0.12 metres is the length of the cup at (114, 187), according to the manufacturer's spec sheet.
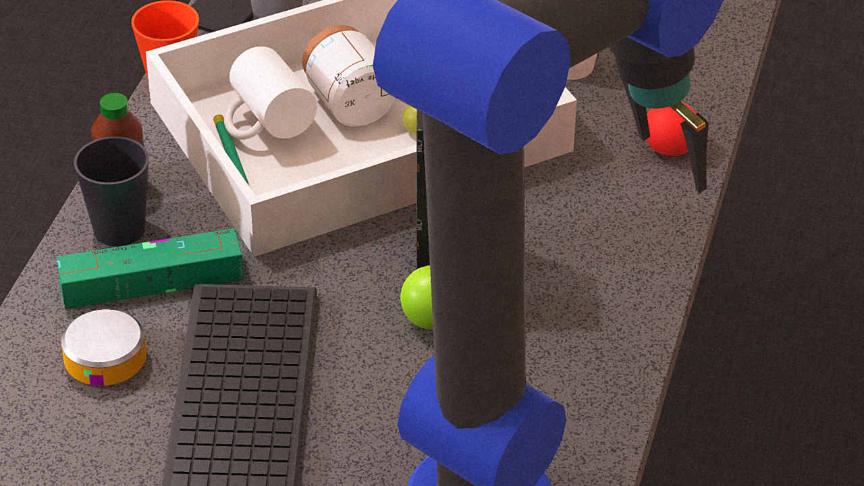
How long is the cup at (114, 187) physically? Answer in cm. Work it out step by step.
Real size ~ 12.0 cm (your figure)
Answer: 12.0 cm
